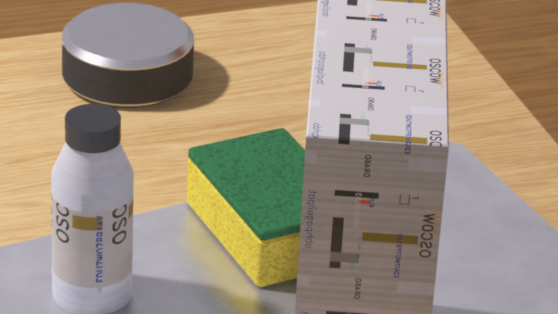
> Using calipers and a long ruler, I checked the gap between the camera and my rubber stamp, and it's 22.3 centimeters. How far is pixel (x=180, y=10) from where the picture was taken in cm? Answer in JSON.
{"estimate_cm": 339.6}
